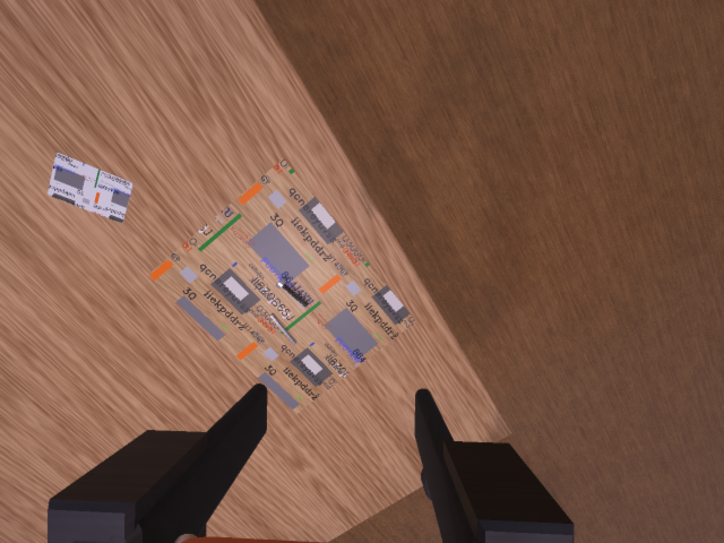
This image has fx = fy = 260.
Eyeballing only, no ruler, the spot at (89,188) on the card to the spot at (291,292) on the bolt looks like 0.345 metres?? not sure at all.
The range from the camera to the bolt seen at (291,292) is 0.361 metres.
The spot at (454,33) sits 0.944 metres from the camera.
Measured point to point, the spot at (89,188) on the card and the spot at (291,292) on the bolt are 0.274 metres apart.
